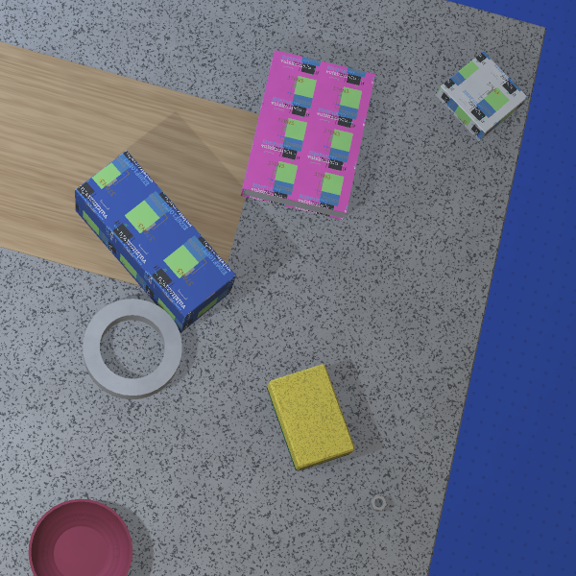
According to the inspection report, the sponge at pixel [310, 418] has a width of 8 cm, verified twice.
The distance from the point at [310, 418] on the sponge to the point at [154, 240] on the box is 30 cm.
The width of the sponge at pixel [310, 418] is 8 cm.
